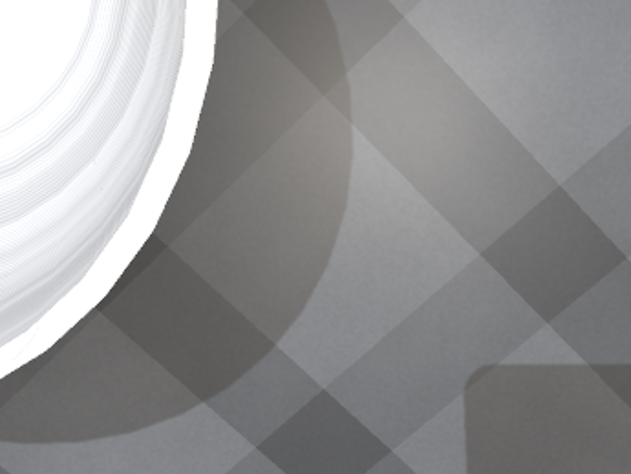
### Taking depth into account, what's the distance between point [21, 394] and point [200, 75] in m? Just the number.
0.088

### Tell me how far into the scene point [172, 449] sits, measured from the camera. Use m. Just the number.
0.147

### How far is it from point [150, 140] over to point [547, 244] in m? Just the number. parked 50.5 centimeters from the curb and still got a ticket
0.066

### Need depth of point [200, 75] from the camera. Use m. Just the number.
0.08

